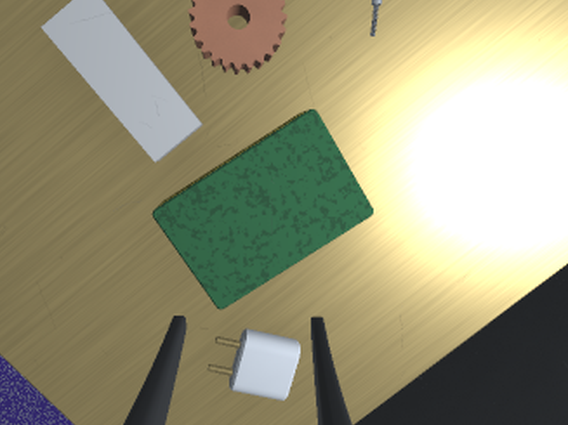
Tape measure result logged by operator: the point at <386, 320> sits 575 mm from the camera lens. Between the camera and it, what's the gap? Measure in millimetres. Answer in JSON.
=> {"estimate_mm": 575}
